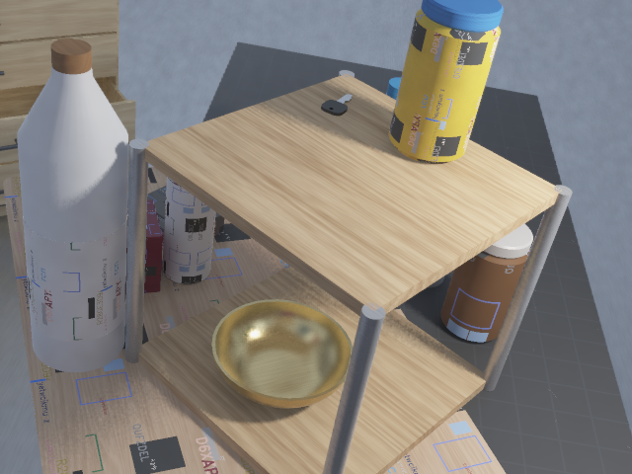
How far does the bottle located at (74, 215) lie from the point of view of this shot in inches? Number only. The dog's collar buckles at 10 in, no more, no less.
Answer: 27
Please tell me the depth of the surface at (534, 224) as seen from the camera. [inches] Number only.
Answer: 44
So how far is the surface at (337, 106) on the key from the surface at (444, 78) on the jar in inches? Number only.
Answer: 5
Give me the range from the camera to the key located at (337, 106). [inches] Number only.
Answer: 30
